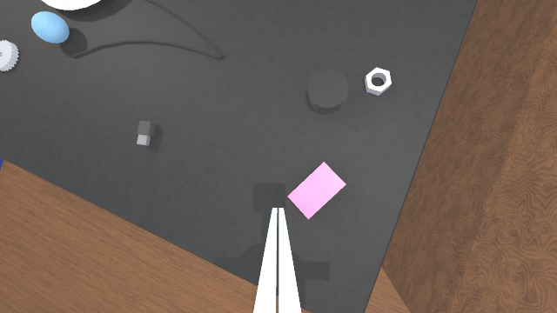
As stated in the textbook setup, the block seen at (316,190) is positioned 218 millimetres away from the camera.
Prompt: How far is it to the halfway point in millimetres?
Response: 109

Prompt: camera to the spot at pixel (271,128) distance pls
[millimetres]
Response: 260

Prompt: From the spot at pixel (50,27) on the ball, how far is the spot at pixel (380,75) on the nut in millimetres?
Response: 370

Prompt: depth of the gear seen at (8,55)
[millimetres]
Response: 330

